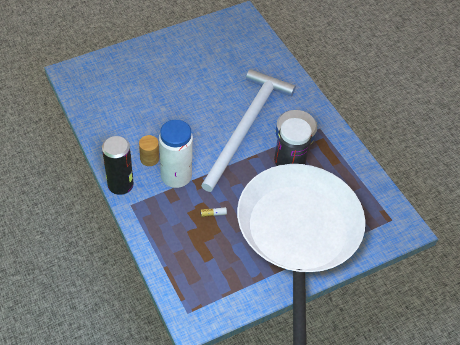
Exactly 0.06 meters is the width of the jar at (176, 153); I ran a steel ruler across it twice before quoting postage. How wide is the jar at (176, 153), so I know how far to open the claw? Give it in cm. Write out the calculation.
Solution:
Physical size ≈ 6.0 cm (from the question)
There's nothing to calculate: the width is 6.0 cm.
